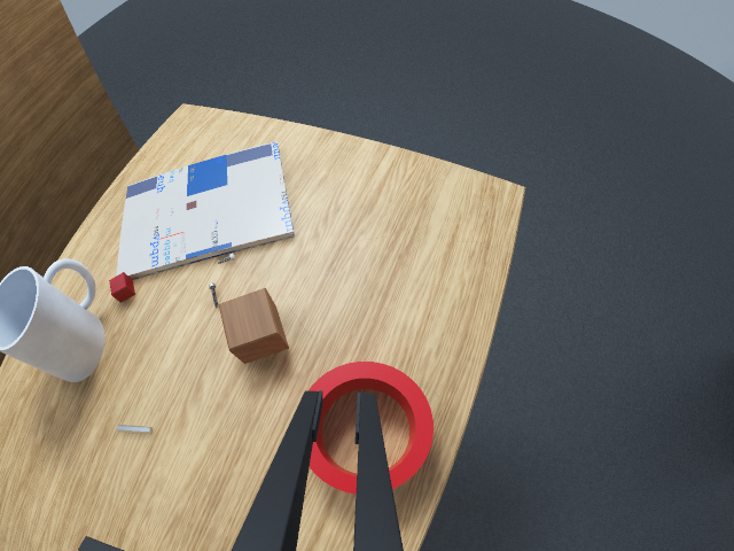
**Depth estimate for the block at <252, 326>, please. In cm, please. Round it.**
~31 centimeters.

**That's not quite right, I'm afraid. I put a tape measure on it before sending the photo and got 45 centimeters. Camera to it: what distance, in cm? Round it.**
45 centimeters.

